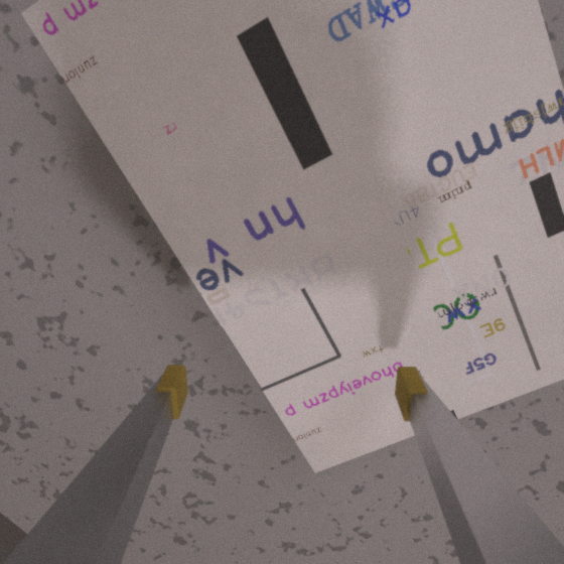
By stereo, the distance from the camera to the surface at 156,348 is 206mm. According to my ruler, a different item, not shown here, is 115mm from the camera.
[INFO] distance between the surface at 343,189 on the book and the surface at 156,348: 112mm
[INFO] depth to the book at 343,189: 149mm
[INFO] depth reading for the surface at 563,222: 151mm
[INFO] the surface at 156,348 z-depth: 206mm
